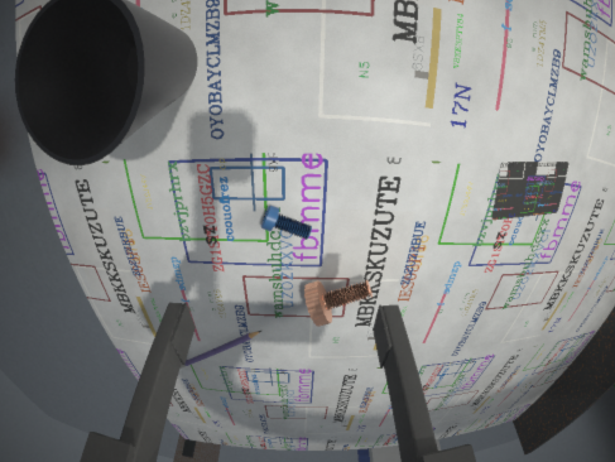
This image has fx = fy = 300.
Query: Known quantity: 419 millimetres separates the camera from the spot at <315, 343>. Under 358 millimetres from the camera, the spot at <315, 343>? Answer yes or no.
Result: No.
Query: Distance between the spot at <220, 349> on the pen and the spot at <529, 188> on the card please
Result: 473 millimetres.
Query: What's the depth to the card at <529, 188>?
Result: 286 millimetres.
